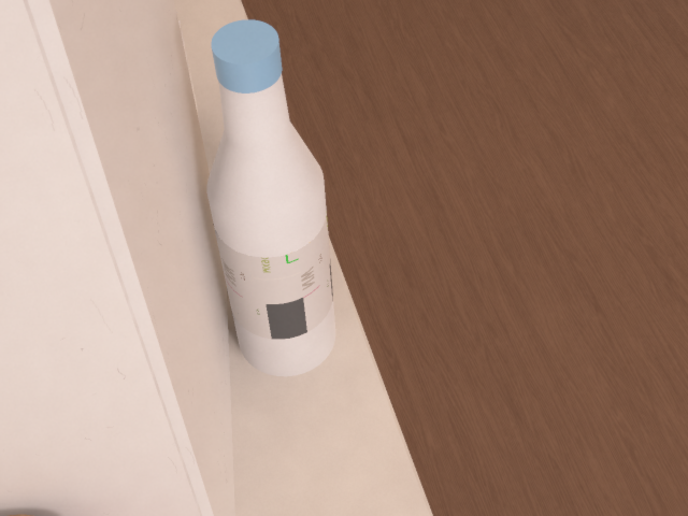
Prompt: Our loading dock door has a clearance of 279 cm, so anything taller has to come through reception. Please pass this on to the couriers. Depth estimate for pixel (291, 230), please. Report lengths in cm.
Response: around 52 cm

